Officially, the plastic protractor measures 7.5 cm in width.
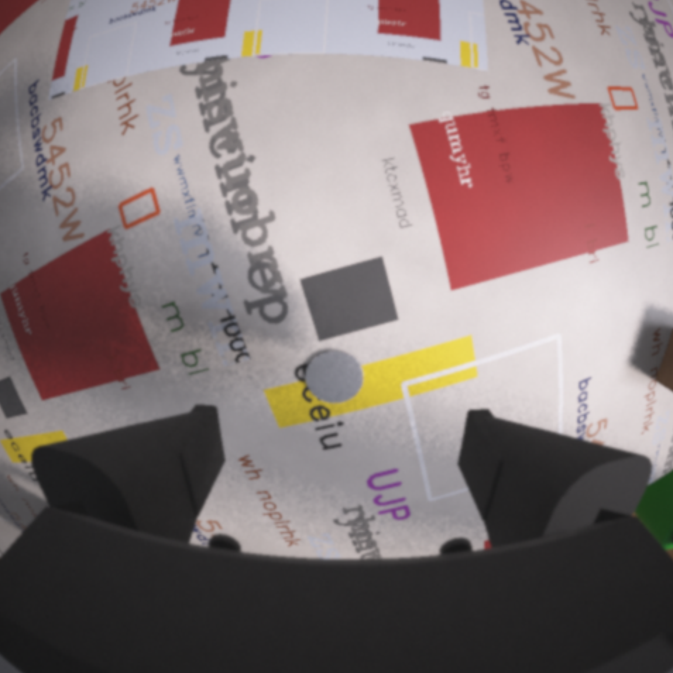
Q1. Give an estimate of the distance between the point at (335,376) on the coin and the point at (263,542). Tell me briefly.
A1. About 12.5 cm.

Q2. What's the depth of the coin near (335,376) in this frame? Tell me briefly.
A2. Looks like 15.1 cm.

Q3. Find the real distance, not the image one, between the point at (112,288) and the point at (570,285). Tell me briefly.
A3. The distance is about 21.1 cm.

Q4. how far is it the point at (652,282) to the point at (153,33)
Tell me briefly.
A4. Around 27.5 cm.

